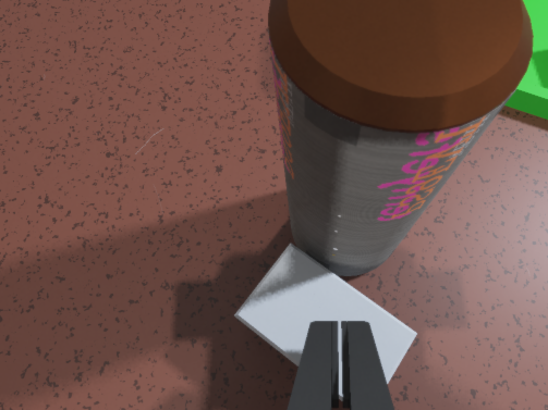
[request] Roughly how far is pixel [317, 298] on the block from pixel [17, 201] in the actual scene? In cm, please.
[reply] 16.1 cm
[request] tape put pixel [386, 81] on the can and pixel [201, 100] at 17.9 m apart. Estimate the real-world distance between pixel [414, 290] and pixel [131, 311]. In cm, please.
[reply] 12.9 cm
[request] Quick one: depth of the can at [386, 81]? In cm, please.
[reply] 6.8 cm
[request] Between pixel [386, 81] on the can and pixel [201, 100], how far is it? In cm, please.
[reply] It looks closer to 17.9 cm, so I'd double-check that 17.9 m.
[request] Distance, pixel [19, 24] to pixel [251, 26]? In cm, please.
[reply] 14 cm
